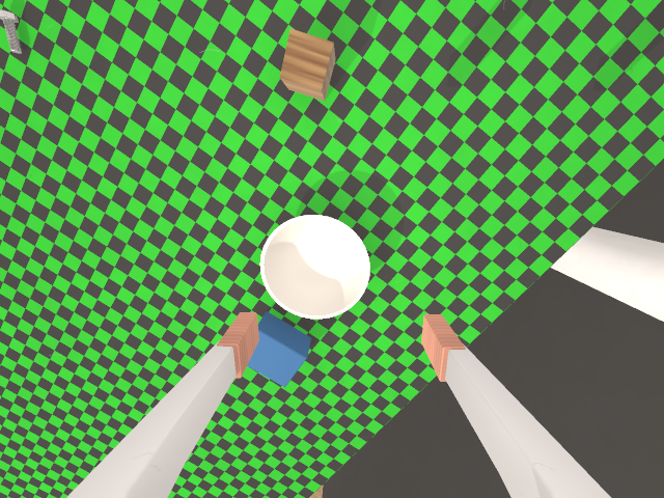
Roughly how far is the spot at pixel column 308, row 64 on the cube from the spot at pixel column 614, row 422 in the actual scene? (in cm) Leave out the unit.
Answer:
62
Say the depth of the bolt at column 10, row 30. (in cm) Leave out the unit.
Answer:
20.6
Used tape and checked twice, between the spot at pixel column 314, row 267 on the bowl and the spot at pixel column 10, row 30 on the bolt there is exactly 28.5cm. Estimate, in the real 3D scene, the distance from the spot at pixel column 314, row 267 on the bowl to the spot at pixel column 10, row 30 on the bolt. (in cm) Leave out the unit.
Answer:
28.5
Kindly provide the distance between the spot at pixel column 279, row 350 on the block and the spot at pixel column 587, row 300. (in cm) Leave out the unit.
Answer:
63.8
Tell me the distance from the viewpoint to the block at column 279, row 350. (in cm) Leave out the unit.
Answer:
23.6
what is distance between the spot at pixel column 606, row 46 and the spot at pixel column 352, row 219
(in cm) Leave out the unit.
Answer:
21.1
